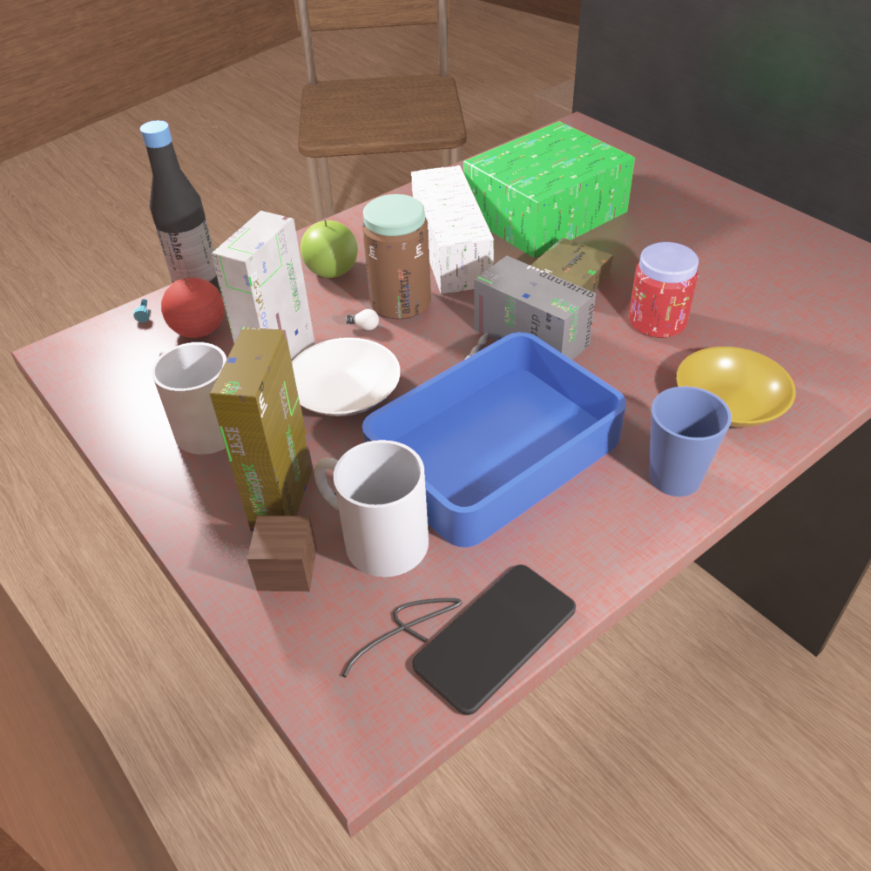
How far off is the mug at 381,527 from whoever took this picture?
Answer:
About 28.8 inches from the camera.
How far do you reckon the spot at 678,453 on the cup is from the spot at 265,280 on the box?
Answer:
Approximately 17.6 inches.
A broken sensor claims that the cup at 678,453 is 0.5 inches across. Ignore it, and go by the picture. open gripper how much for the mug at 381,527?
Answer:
3.2 inches, roughly.
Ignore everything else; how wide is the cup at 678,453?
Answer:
Looks like 2.5 inches.
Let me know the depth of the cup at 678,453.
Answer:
Around 31 inches.
